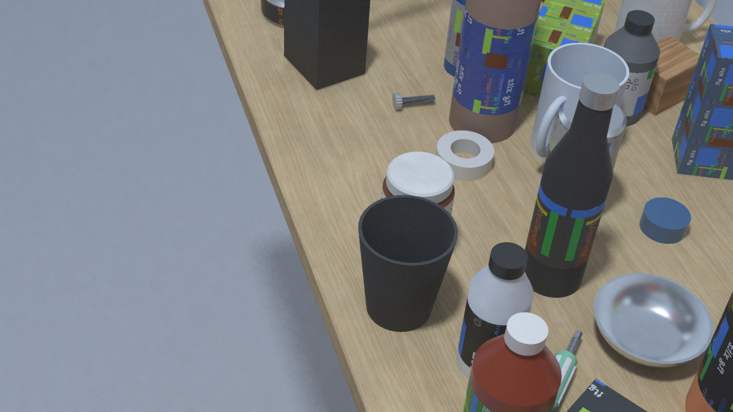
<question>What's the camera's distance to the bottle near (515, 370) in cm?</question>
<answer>76.8</answer>
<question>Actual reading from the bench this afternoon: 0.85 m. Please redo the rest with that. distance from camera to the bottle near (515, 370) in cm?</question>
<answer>85</answer>
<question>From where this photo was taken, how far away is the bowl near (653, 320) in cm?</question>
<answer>108.8</answer>
